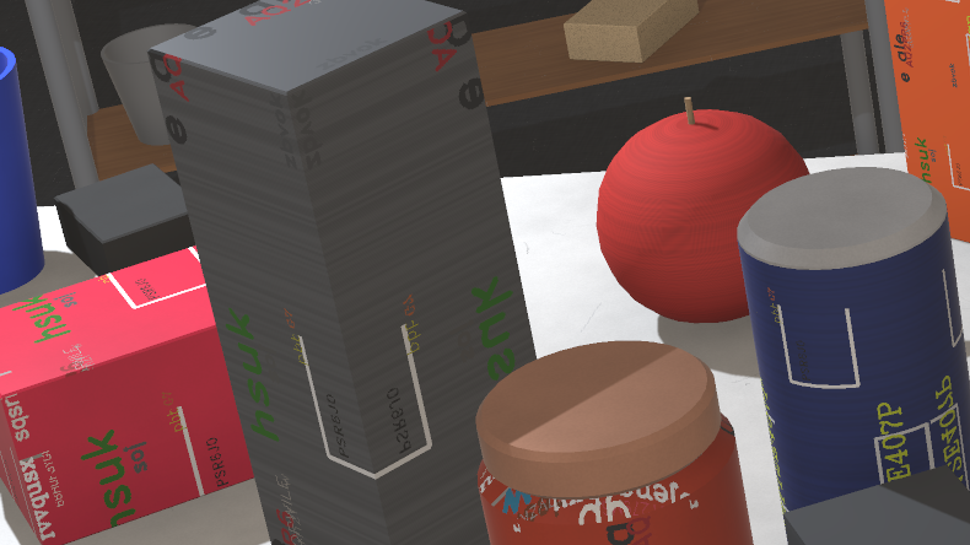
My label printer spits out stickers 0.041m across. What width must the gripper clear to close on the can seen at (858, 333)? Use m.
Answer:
0.064 m
